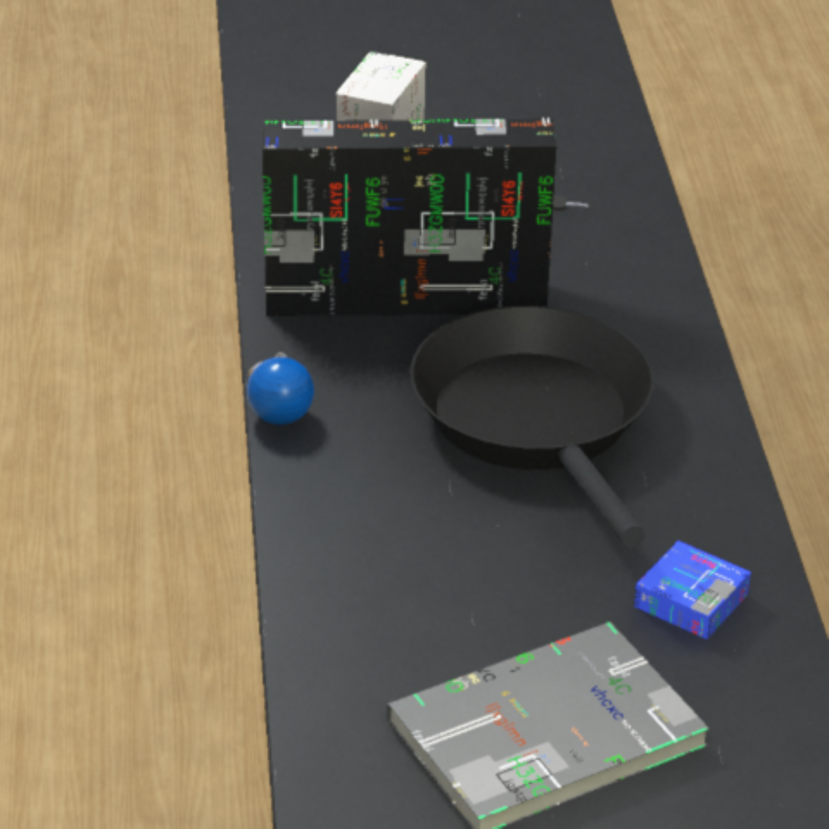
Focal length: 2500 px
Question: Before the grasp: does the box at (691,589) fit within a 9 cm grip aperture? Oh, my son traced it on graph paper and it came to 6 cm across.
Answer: yep

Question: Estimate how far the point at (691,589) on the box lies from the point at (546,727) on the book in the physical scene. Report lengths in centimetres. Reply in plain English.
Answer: The distance from the point at (546,727) on the book to the point at (691,589) on the box is 16 cm.

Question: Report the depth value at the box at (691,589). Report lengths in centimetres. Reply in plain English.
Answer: The distance between the lens and the box at (691,589) is 165 cm.

